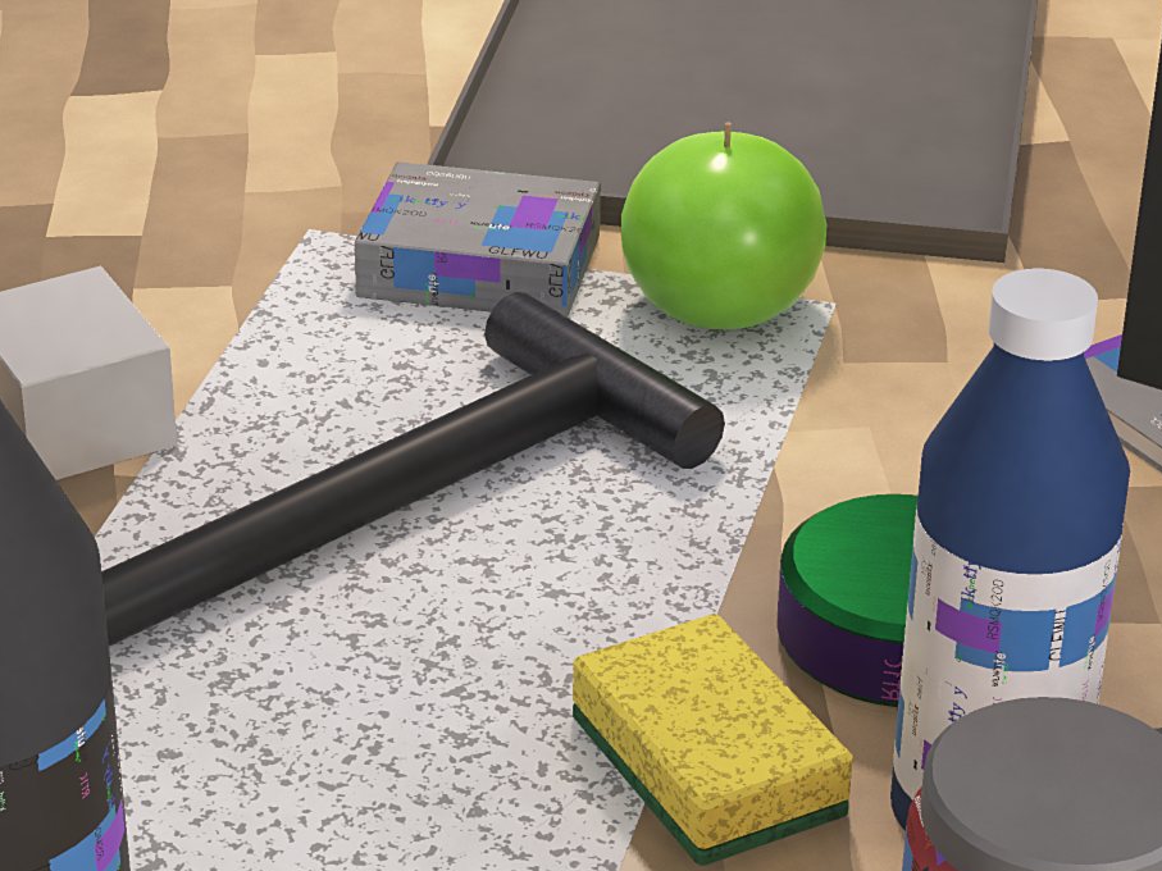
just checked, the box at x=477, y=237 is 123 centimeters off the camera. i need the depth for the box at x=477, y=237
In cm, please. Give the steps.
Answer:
Depth = 123.0 cm (from the question)
There's nothing to calculate: the depth is 123.0 cm.
